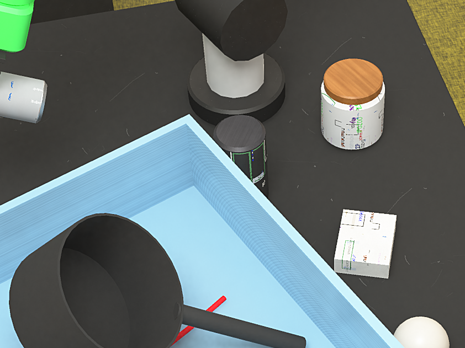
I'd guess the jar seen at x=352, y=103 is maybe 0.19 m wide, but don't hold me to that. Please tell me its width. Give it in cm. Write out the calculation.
Distance from the camera: about 159.6 cm
Endpoints: (321, 103), (384, 103)
Size in the image = 384 - 321 = 63 px
Focal length: about 1190 px
Real size = distance from the camera * size in the image / focal length = 159.6 * 63 / 1190 = 8.4 cm
